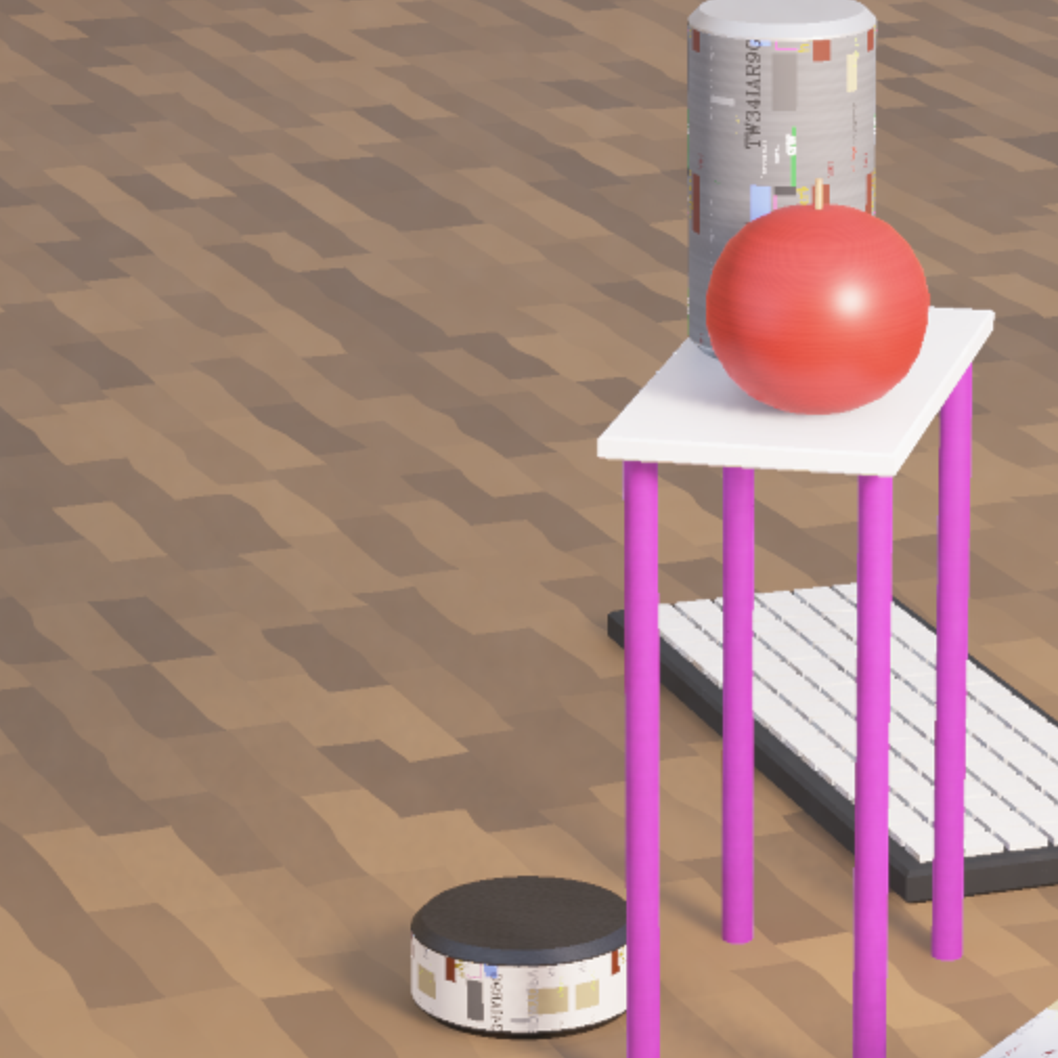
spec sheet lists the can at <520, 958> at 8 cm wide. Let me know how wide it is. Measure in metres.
0.08 m
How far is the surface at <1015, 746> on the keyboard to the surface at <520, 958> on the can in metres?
0.35 m
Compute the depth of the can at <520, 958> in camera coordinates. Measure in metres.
1.96 m
